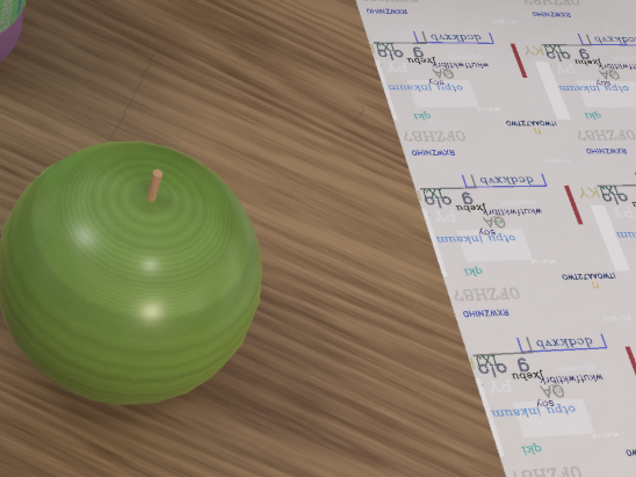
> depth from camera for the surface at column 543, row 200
I'd estimate 0.567 m.
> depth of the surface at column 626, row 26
Its depth is about 0.632 m.
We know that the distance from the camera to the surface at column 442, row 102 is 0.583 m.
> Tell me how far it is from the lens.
Based on your figure, 0.583 m.
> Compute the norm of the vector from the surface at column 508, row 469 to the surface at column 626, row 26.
It comes to 0.21 m.
